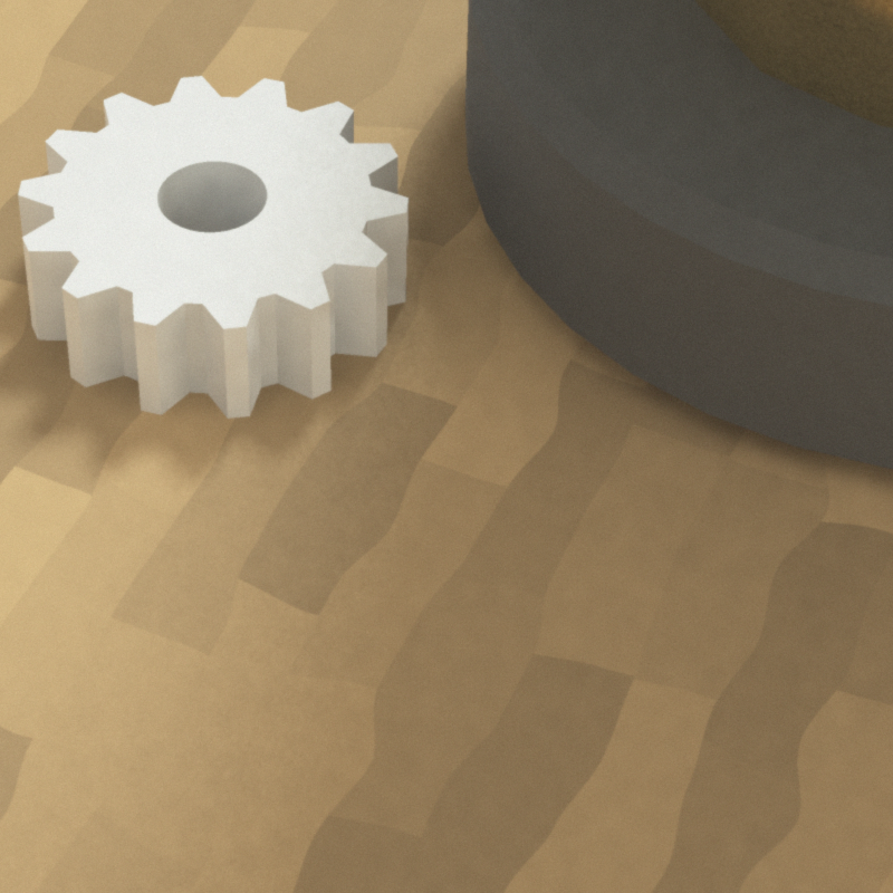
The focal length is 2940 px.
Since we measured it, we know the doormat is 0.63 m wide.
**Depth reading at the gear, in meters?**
0.385 m

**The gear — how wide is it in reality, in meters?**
0.052 m

